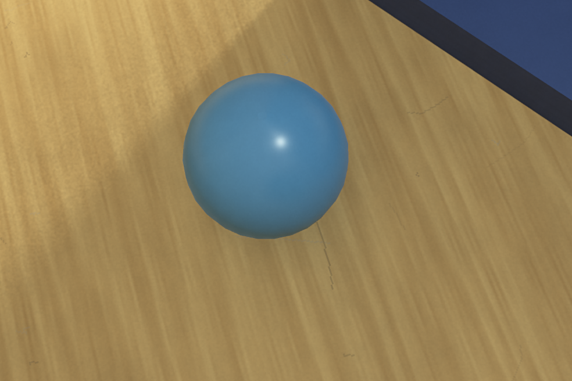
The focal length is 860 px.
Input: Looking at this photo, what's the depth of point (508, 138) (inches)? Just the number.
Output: 9.7
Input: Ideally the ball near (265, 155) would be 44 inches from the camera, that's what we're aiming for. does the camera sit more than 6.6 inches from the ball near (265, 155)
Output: Yes.
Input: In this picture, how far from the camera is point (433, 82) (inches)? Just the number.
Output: 10.1
